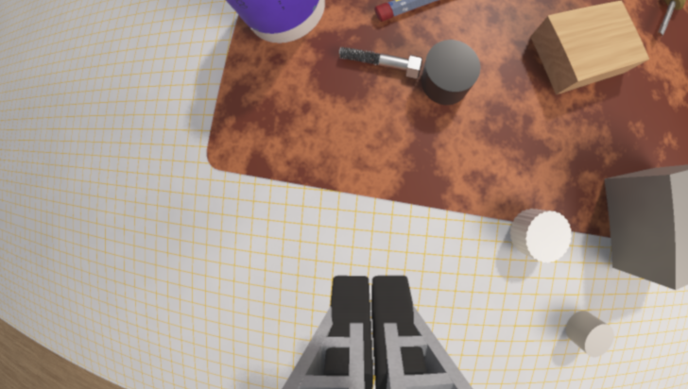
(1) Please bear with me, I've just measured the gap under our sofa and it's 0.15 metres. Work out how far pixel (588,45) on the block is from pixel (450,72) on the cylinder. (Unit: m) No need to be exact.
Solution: 0.09
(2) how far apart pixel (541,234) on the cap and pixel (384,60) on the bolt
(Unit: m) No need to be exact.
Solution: 0.13
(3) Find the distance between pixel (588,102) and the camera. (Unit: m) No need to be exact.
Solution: 0.19
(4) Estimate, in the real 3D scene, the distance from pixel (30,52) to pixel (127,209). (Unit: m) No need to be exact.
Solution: 0.24
